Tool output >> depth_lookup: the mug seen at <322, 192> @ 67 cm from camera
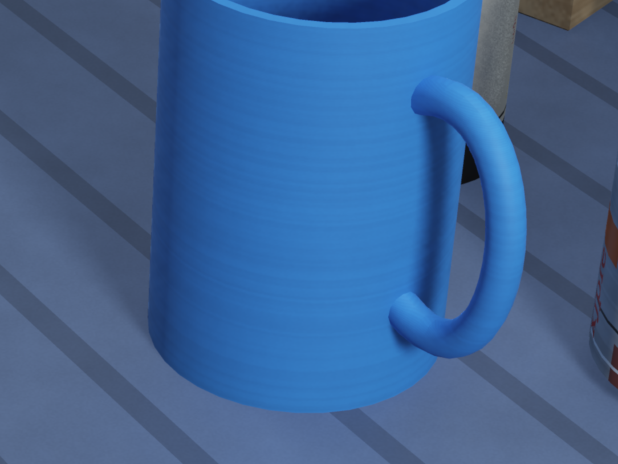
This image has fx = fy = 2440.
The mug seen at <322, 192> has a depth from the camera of 67 cm.
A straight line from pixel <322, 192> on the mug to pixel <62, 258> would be 13 cm long.
